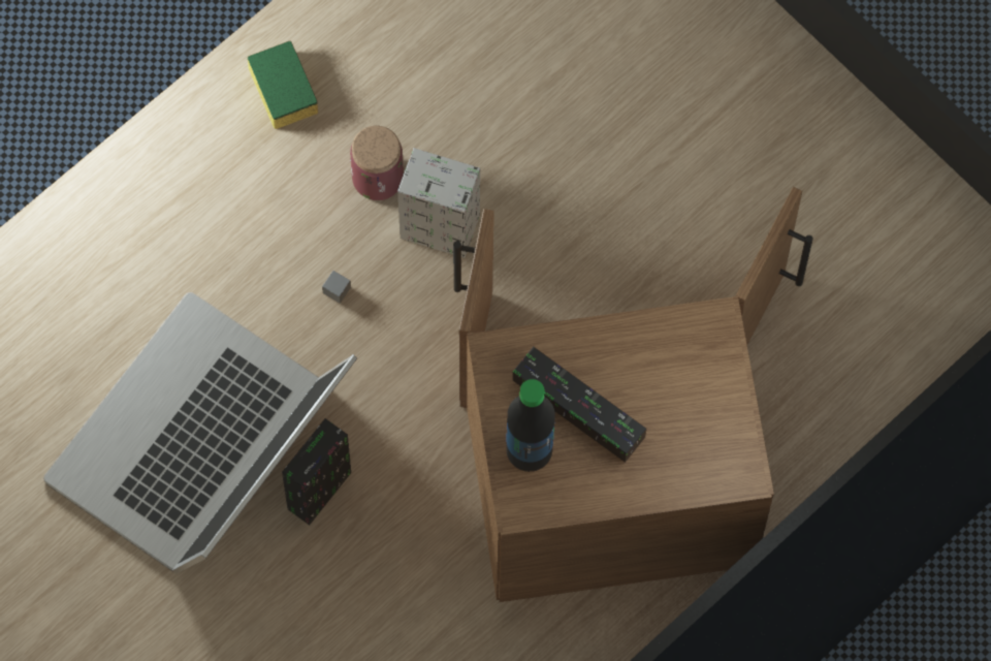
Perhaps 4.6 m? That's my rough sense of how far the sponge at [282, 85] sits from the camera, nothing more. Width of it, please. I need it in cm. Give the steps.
Distance ≈ 539.3 cm
Edge pixels: (259, 94), (305, 75)
Size in the image = √((305 − 259)² + (94 − 75)²) = 50 px
Focal length ≈ 3820 px
True size = distance × size in the image ÷ focal length = 539.3 × 50 ÷ 3820 = 7.1 cm
